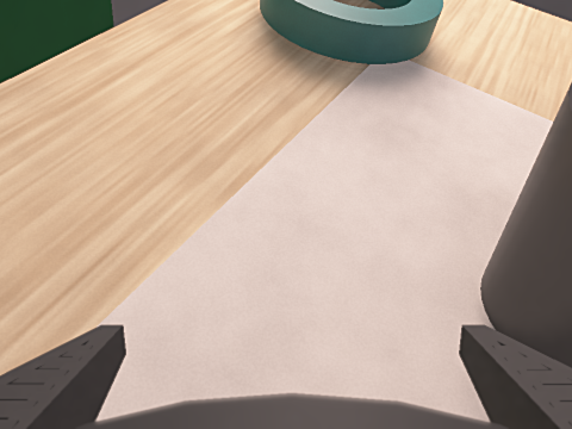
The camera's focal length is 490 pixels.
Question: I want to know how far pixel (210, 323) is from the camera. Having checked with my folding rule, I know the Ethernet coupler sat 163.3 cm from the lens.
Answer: ~15.8 cm.

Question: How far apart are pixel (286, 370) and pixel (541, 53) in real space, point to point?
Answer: ~30.3 cm.

